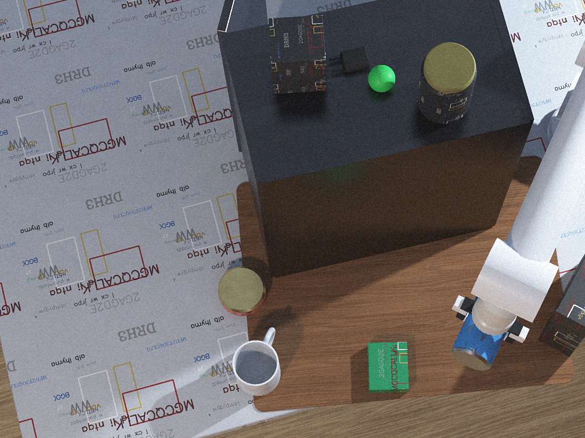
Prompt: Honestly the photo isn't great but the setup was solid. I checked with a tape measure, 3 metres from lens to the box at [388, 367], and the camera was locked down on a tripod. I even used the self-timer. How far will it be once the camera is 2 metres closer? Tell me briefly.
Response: That comes to 1 metre.

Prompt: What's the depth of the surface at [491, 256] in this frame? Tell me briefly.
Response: The depth is 2.4 metres.

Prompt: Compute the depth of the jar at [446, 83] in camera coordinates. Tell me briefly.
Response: That's 2.36 metres.

